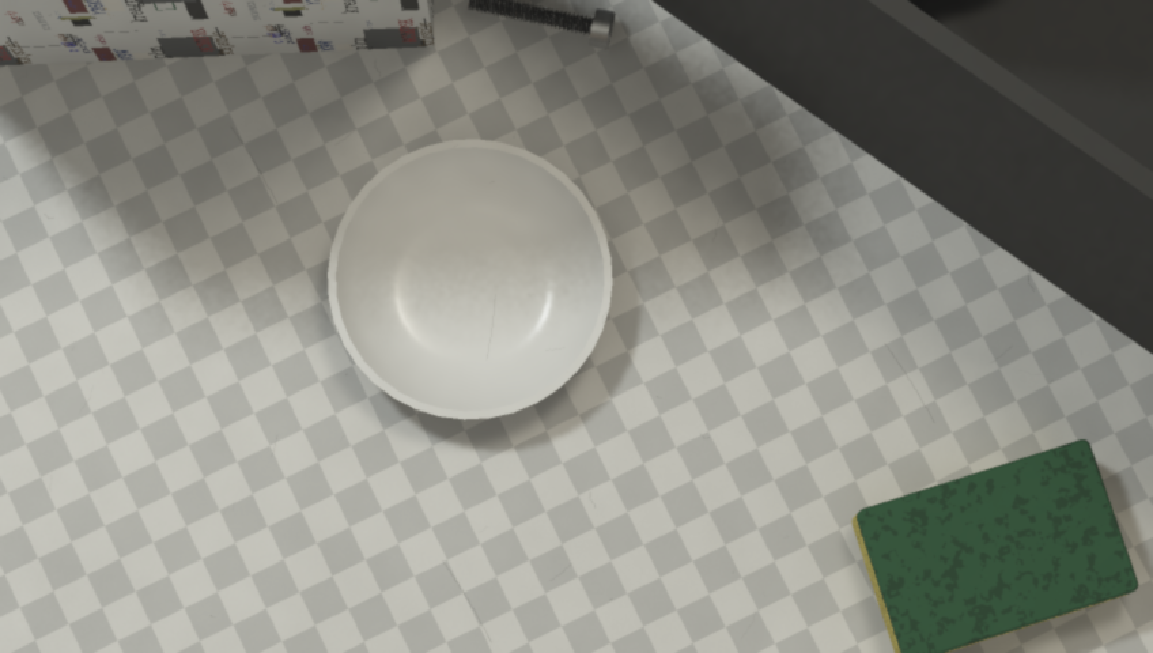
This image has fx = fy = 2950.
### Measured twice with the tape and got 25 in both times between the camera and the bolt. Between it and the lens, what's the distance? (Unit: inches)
25

